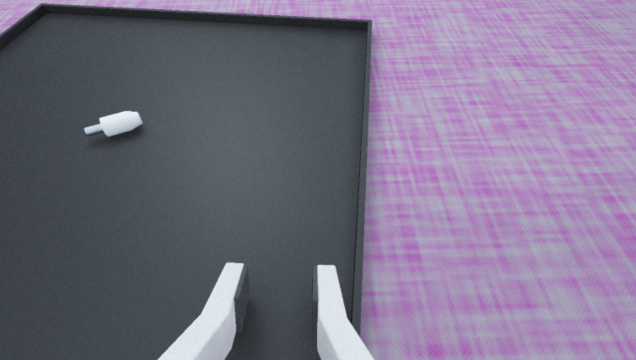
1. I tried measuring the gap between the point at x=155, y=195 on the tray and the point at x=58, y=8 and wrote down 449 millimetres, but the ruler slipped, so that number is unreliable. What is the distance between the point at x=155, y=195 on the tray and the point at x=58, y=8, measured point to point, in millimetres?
250 millimetres
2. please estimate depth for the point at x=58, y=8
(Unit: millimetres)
301 millimetres
